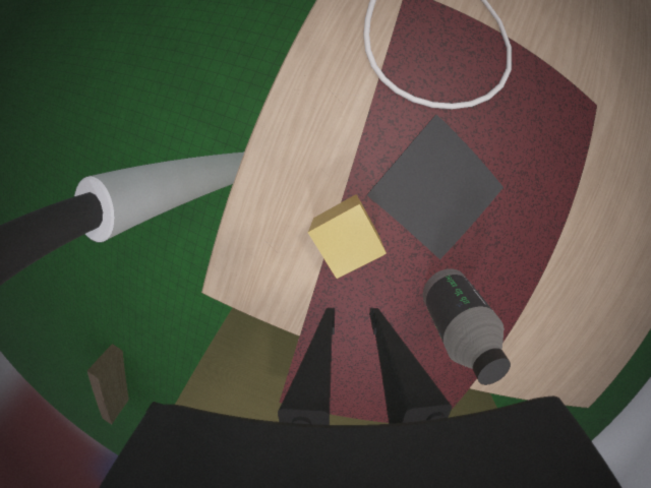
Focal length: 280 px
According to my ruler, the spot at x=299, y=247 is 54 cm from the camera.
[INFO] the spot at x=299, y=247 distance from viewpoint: 54 cm
